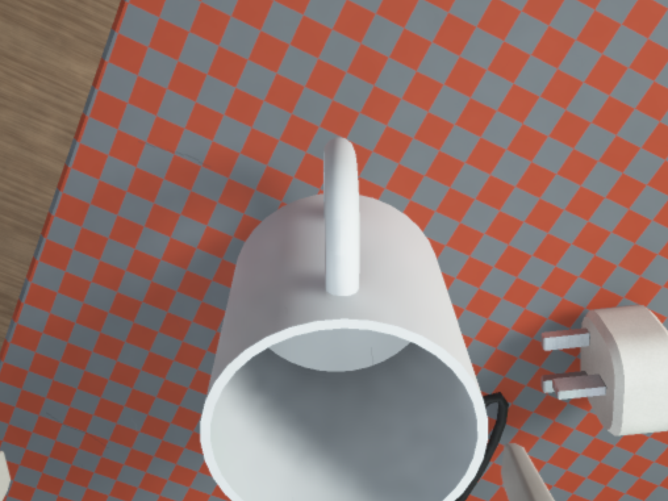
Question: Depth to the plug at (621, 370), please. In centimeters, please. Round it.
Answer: 26

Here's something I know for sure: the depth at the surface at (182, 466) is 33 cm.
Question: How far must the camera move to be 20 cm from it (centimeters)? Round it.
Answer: 13

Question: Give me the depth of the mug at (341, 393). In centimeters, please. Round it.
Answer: 29

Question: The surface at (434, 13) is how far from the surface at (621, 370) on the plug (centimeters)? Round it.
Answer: 15

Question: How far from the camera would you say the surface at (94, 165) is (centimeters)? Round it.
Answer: 26

